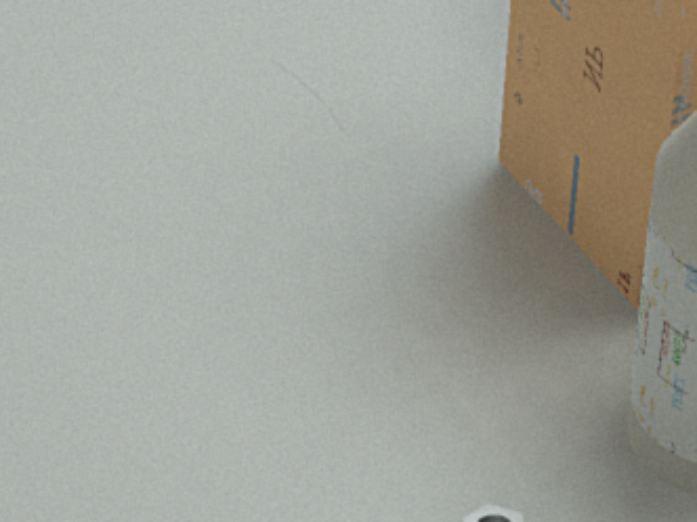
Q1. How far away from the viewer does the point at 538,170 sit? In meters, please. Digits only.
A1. 1.56

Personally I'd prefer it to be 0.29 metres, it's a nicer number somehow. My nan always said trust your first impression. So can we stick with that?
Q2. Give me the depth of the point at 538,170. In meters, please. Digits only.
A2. 1.56

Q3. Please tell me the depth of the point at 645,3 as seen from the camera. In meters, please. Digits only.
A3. 1.45

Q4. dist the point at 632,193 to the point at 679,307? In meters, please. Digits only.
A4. 0.09

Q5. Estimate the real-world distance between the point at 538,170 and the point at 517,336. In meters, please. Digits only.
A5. 0.07

